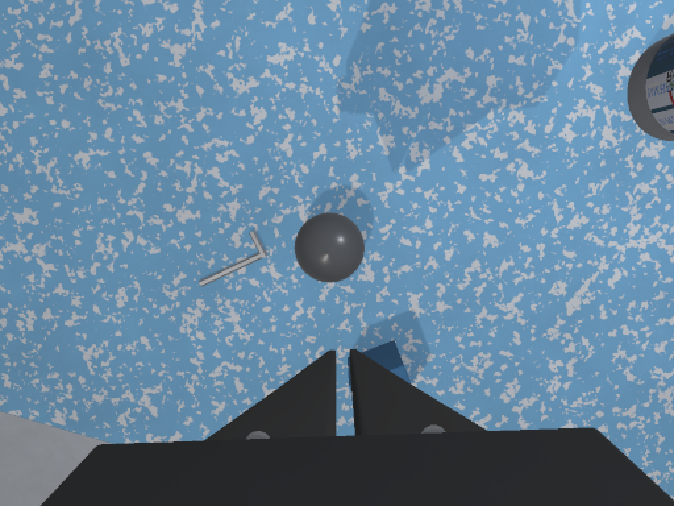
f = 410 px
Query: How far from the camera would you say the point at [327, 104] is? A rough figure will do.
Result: 10 in
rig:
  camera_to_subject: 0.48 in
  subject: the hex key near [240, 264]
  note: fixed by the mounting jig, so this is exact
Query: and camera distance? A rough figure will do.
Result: About 10 in, going by the photo. Is 0.48 in a typo?
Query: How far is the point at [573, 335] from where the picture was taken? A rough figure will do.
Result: 10 in
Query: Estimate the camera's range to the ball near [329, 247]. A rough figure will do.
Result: 8 in
